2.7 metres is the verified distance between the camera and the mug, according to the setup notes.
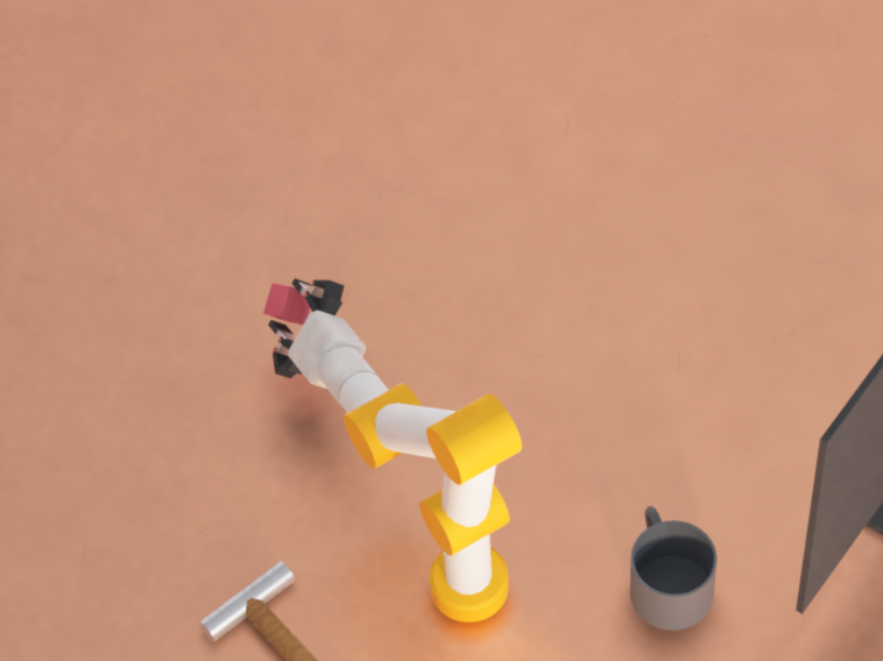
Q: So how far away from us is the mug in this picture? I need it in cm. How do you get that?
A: Depth: about 270.0 cm, as given
So the depth is 270.0 cm.
